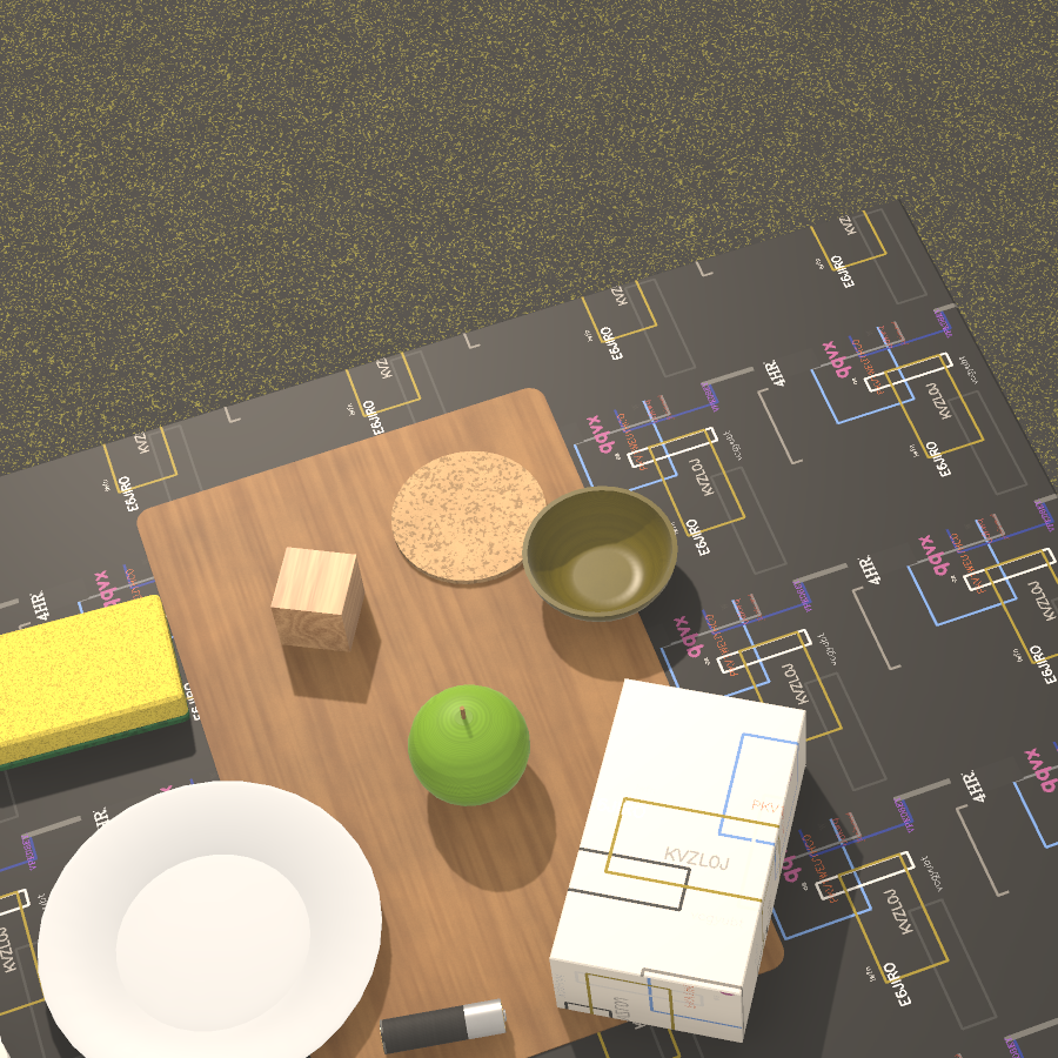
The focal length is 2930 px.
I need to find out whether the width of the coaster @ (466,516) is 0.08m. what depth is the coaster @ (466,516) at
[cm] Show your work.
Actual size ≈ 8.1 cm
Edge pixels: (401, 490), (522, 539)
Size in pixels = √((522 − 401)² + (539 − 490)²) = 131 px
Distance from the camera = focal length × actual size / size in pixels = 2930 × 8.1 / 131 = 181.2 cm
